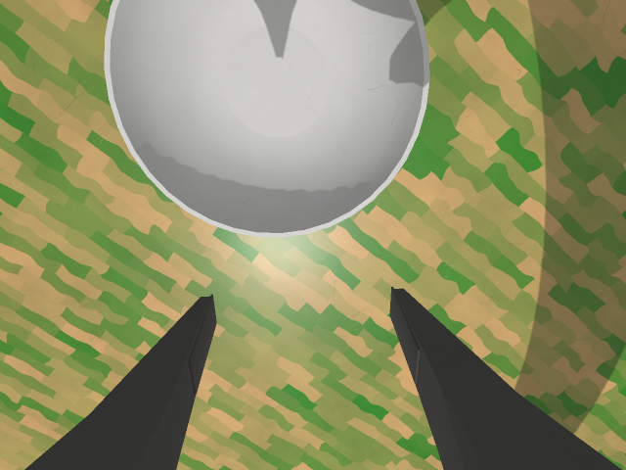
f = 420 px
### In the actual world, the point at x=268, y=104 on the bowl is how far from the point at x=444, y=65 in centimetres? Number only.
12

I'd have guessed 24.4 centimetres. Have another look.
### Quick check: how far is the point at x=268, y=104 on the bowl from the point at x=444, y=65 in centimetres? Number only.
12

